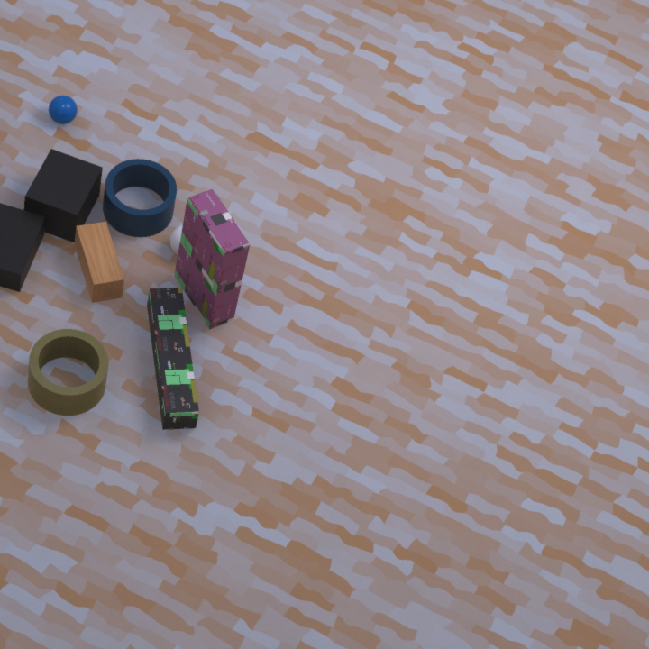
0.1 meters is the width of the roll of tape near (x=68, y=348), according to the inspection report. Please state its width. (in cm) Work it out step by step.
Real size = 10.0 cm (your figure)
Answer: 10.0 cm
